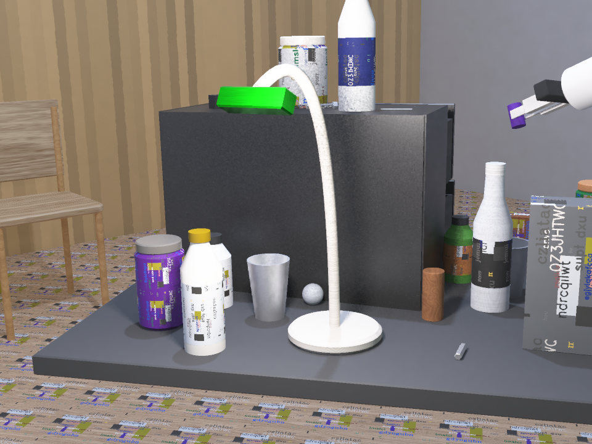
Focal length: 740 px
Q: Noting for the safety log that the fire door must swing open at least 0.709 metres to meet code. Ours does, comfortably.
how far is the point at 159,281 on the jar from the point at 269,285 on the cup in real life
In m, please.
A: 0.163 metres
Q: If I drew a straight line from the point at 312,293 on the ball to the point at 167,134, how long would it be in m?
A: 0.369 metres
